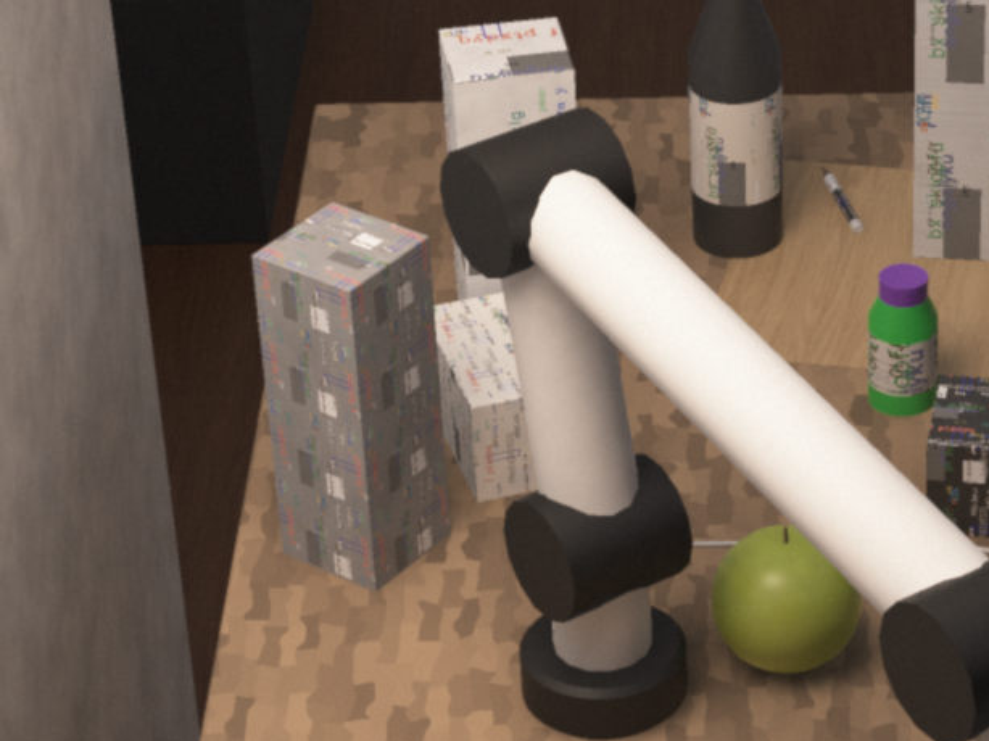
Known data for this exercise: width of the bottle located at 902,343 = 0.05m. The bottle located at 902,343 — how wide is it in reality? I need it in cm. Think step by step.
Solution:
Real span = 5.0 cm (your figure)
Answer: 5.0 cm
